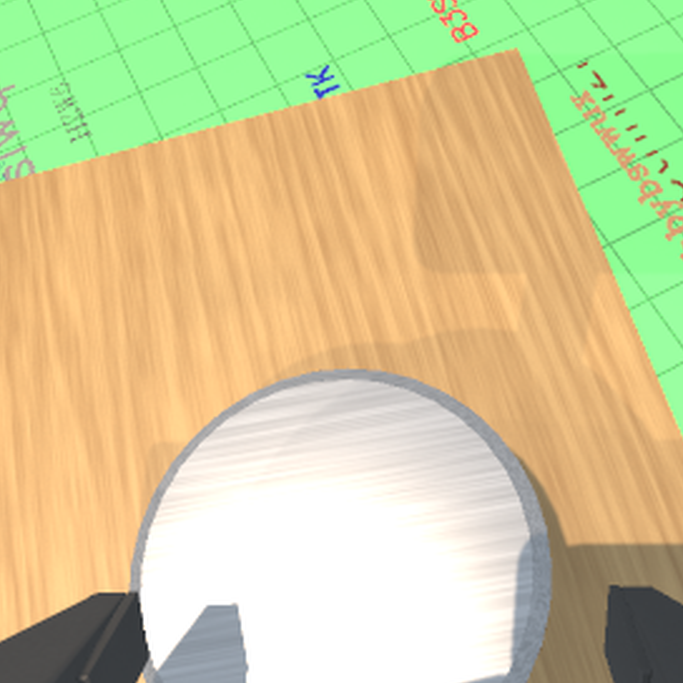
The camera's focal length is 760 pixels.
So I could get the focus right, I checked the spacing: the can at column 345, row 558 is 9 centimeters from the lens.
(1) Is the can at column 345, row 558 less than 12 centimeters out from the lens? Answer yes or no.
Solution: Yes
